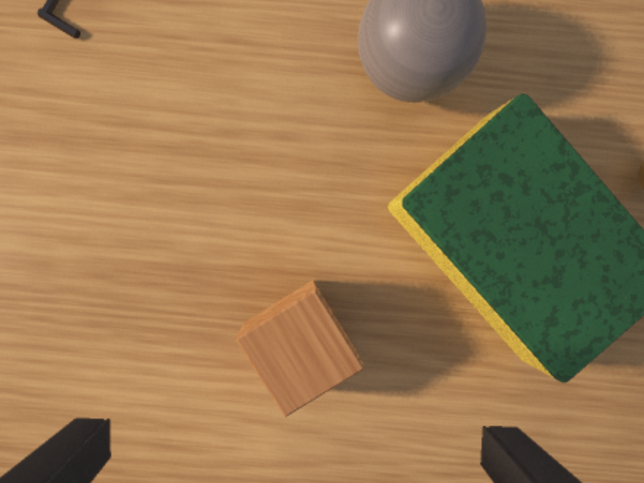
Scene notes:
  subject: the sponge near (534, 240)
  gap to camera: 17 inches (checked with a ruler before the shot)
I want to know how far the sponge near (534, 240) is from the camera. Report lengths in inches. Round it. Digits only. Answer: 17
